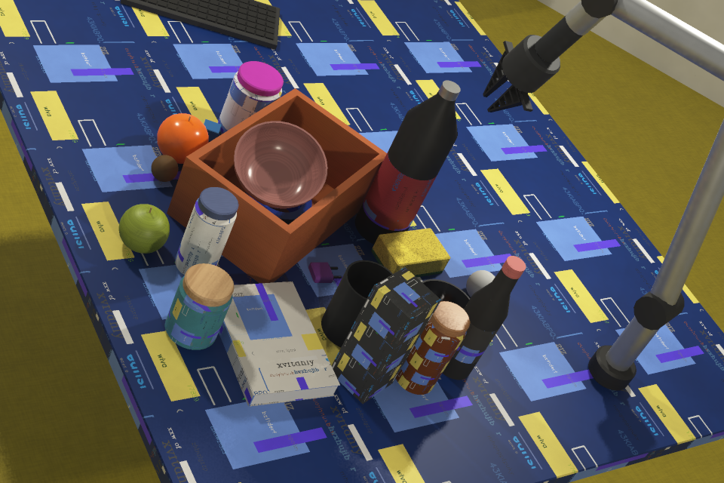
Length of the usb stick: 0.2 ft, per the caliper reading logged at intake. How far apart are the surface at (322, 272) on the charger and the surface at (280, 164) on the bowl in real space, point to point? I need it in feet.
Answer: 0.6 ft.
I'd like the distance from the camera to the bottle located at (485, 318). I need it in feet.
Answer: 5.8 ft.
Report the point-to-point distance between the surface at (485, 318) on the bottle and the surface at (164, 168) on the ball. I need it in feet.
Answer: 1.8 ft.
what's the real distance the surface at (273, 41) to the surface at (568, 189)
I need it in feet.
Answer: 2.1 ft.
